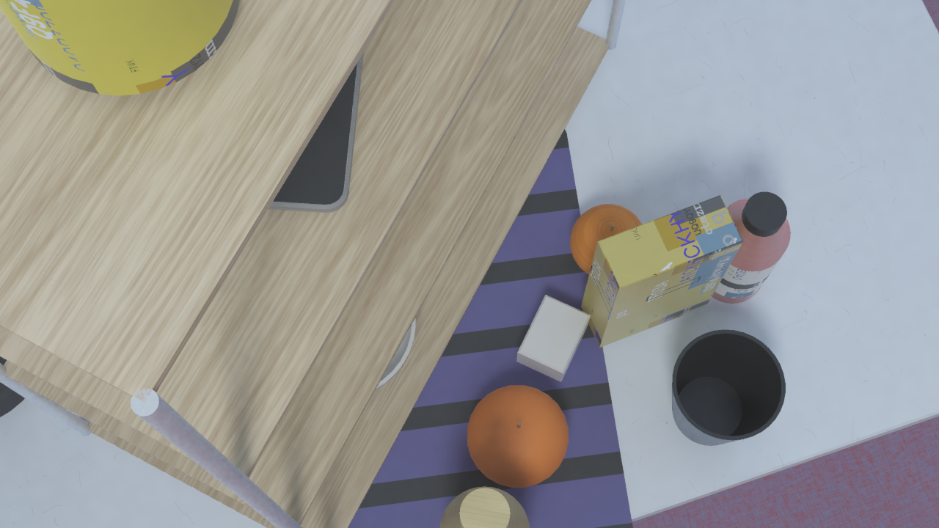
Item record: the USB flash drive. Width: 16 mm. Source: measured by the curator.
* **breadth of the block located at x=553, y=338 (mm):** 39
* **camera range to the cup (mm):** 1021
